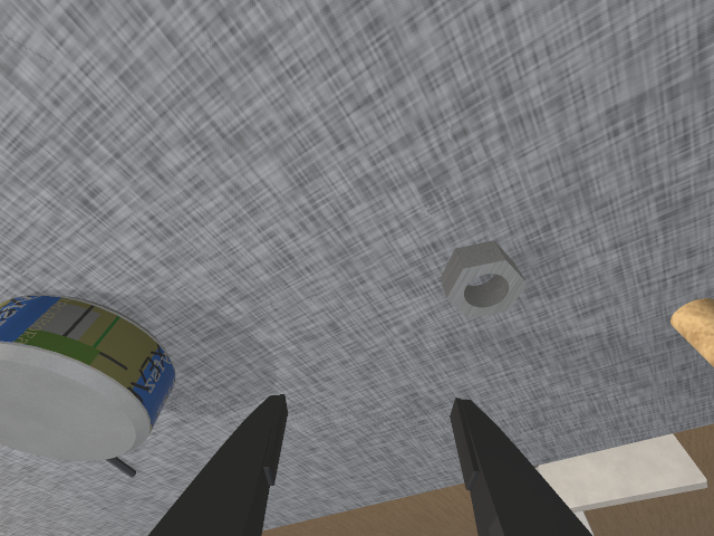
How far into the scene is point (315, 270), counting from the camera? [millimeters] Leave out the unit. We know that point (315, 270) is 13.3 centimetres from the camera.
133

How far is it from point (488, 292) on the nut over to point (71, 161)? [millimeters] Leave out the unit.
148

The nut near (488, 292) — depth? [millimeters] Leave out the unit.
131

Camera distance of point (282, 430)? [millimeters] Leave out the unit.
113

